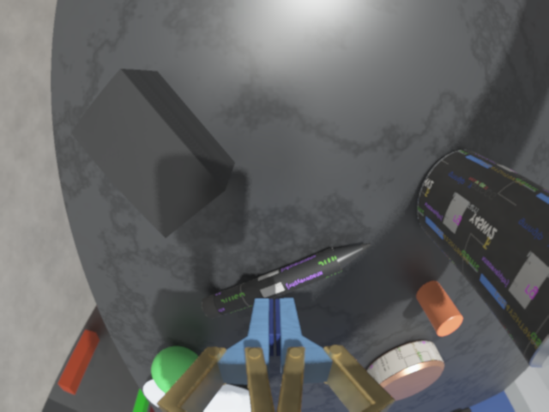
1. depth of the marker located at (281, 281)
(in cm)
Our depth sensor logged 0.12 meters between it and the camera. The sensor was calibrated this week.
12
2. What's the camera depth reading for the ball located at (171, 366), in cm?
13.3
